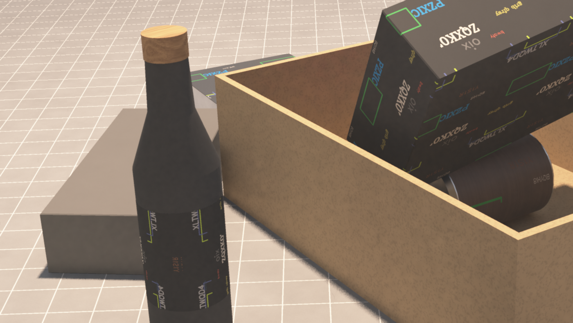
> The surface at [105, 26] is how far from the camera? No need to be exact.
~1.58 metres
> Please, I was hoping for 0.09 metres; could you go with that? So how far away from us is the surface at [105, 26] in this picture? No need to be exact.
~1.58 metres
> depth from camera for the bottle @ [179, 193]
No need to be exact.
~0.69 metres
